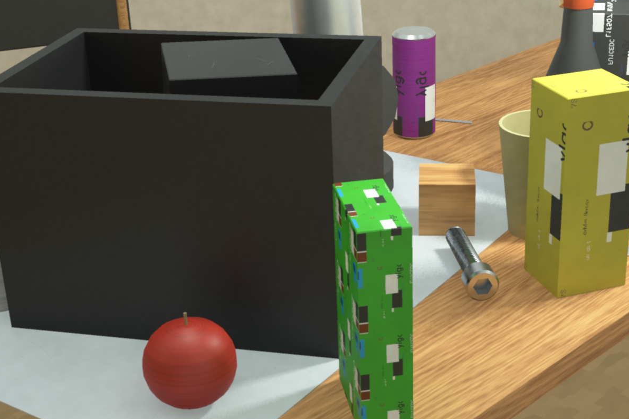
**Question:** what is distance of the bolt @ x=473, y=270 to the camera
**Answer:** about 994 mm

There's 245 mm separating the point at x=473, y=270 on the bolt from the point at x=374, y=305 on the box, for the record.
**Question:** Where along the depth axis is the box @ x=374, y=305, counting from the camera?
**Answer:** about 764 mm

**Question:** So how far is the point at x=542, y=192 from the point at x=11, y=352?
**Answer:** about 482 mm

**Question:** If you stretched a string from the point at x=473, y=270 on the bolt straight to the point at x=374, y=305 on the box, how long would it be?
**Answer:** 245 mm

